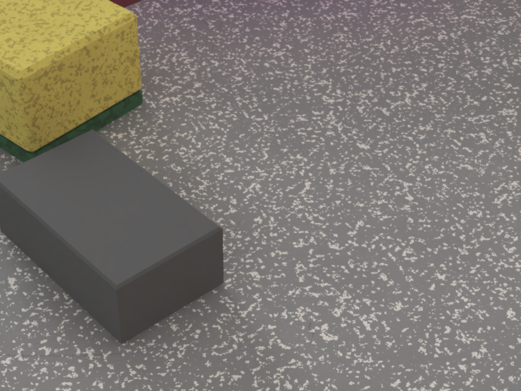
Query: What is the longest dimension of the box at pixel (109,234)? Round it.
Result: approximately 7 centimeters
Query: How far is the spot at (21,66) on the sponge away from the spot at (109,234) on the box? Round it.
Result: approximately 8 centimeters
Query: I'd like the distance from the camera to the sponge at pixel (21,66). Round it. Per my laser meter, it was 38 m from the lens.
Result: It looks closer to 38 centimeters, so I'd double-check that 38 m.
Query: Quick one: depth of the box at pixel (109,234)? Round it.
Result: approximately 33 centimeters
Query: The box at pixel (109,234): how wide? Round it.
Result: approximately 5 centimeters
